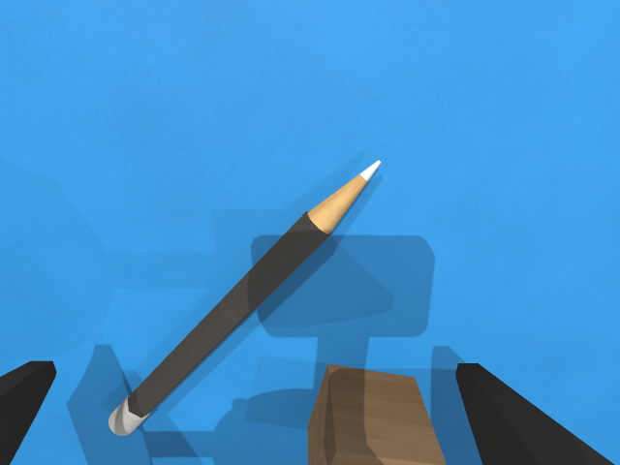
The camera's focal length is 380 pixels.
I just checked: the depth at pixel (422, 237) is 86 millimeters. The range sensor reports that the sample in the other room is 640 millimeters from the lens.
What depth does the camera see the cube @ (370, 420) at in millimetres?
The camera is 88 millimeters from the cube @ (370, 420).
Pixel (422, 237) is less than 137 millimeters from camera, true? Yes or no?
yes
